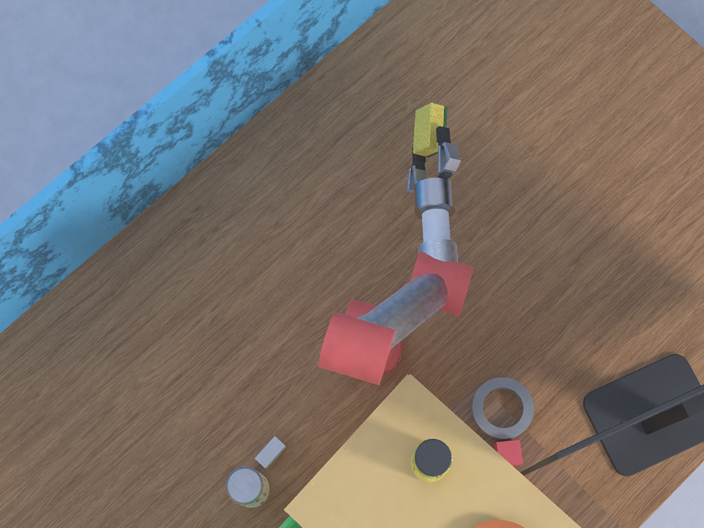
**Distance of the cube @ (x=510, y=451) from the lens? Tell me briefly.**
Looks like 1.91 m.

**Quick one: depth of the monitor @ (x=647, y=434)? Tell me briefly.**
Somewhere near 1.94 m.

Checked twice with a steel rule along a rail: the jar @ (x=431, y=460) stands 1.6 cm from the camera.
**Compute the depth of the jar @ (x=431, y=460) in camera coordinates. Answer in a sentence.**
1.6 cm can't be right. It looks like about 1.6 m.

